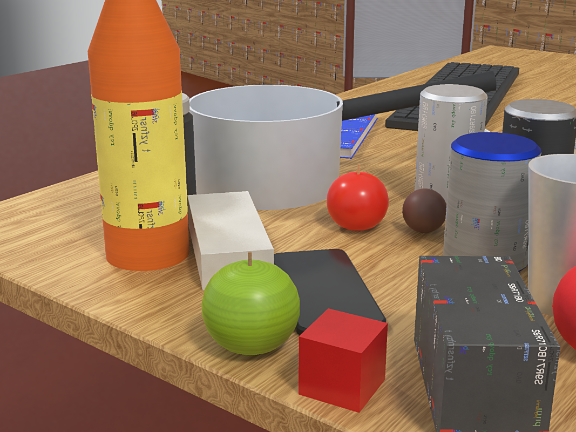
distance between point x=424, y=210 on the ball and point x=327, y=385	29 centimeters
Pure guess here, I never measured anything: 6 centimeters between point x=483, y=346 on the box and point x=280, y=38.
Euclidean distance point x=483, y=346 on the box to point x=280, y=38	438 centimeters
